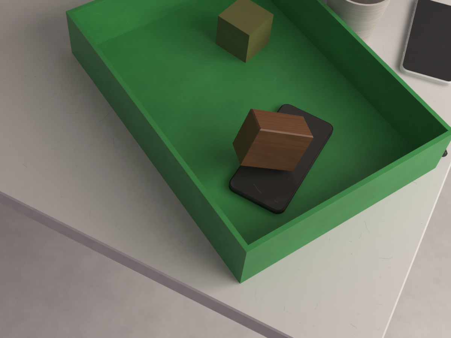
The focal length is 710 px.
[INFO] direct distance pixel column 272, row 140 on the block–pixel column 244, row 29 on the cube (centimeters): 19.5
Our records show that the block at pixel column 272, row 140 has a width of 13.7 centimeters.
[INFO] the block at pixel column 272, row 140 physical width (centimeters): 13.7
